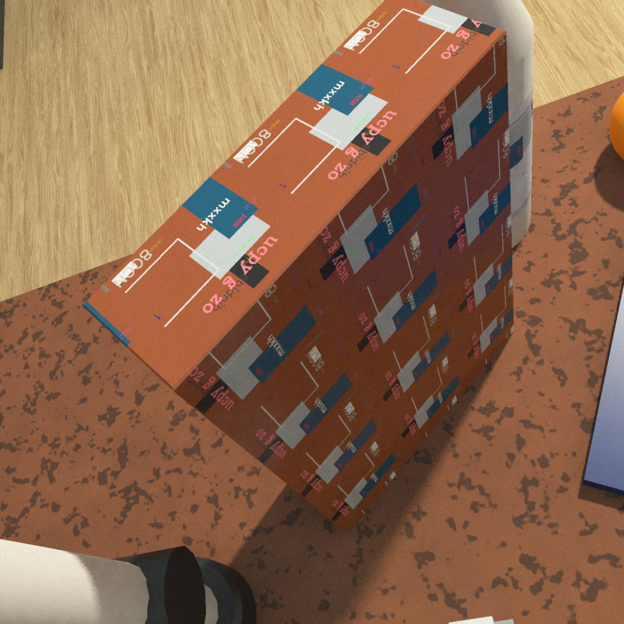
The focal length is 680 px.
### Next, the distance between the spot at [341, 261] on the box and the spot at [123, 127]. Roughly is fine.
156 cm

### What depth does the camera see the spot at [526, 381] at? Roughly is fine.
49 cm

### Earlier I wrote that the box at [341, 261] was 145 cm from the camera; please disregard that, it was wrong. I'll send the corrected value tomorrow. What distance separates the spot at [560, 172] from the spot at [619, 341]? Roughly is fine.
16 cm

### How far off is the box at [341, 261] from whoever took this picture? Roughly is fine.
27 cm

